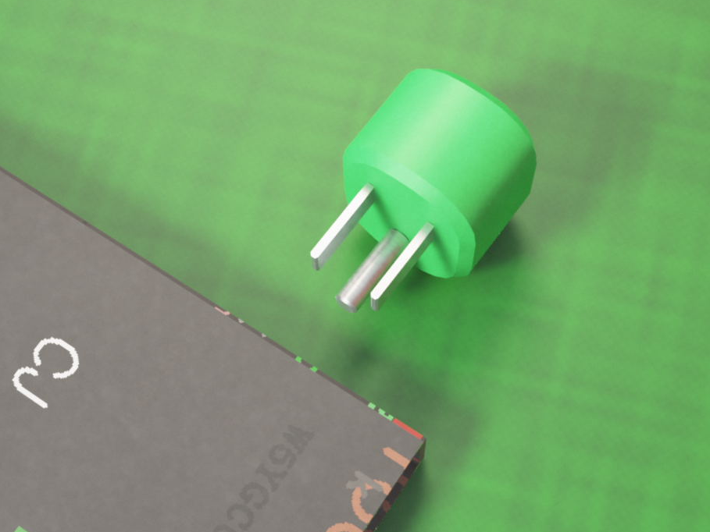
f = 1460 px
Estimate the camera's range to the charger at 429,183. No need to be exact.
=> 0.24 m
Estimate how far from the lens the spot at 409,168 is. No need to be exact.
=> 0.24 m
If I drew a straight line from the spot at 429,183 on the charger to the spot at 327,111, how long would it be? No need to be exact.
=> 0.05 m
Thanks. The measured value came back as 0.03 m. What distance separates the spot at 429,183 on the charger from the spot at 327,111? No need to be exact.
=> 0.03 m
